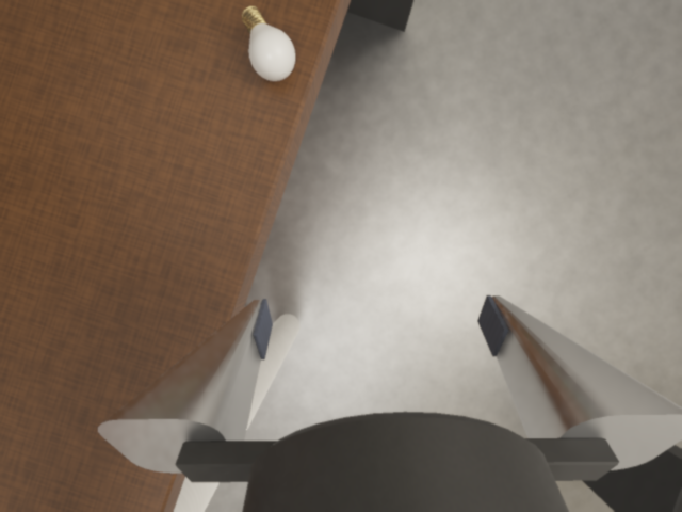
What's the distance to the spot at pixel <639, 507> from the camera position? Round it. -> about 87cm
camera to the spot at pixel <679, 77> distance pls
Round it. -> about 113cm
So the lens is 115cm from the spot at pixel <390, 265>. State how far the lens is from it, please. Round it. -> 115cm
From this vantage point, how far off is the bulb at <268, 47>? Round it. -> about 18cm
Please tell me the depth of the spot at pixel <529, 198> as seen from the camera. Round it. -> about 115cm
